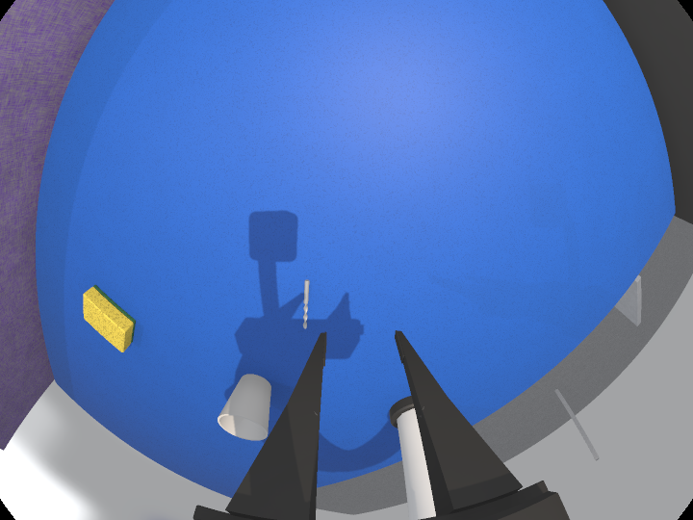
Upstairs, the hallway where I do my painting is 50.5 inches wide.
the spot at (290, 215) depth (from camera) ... 9.9 inches
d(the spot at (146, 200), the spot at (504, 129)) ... 15.9 inches
